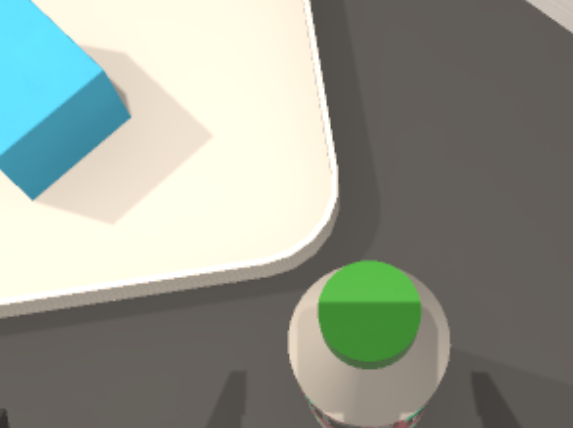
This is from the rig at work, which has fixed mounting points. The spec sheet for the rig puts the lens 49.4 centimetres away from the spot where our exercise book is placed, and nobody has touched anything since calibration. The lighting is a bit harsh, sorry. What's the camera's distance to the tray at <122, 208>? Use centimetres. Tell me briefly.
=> The camera is 39.1 centimetres from the tray at <122, 208>.
